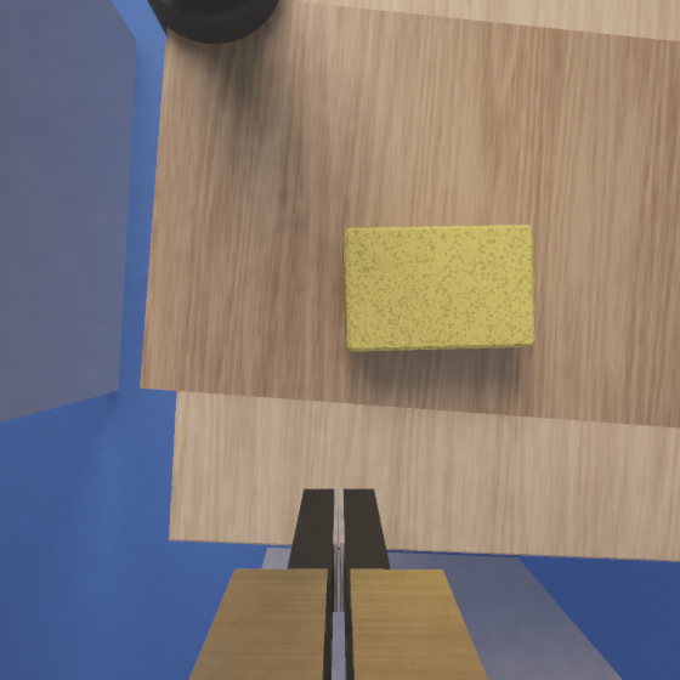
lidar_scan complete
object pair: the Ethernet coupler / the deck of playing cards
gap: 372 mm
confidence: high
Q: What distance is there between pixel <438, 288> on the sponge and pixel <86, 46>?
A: 859 mm.
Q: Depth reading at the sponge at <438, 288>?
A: 240 mm.
